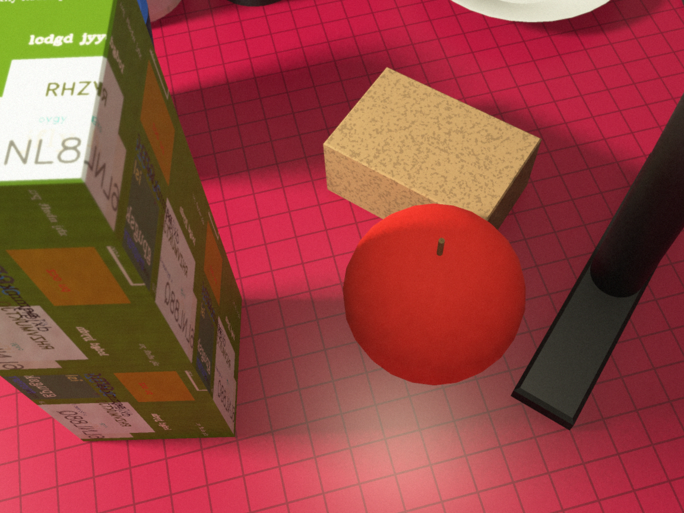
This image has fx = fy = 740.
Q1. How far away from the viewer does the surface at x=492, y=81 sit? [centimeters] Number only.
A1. 44.5

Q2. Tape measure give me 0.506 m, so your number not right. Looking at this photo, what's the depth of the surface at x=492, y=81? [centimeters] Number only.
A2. 50.6

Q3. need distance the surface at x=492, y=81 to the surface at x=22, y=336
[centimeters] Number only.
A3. 35.3

